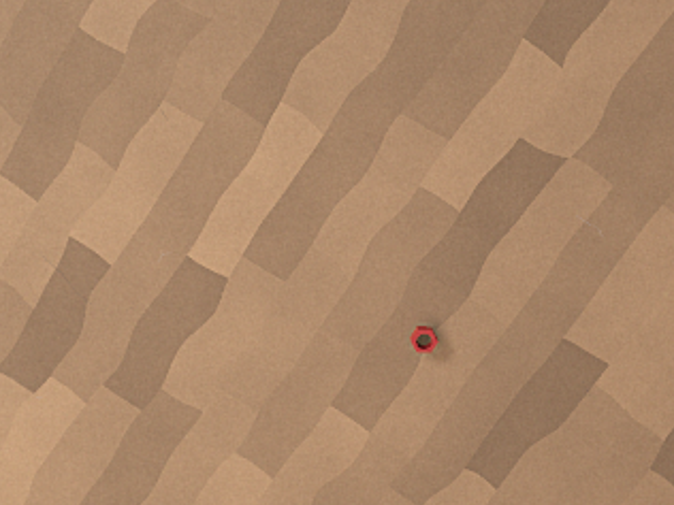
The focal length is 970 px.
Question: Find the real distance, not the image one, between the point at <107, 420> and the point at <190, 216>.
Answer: Around 9.7 cm.

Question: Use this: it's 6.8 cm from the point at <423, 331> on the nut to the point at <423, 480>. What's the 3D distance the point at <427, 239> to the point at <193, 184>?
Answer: 9.7 cm

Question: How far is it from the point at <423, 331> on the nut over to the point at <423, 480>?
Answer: 6.8 cm

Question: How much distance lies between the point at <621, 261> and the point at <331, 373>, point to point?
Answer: 12.6 cm

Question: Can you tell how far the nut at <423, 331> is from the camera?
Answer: That's 39.5 cm.

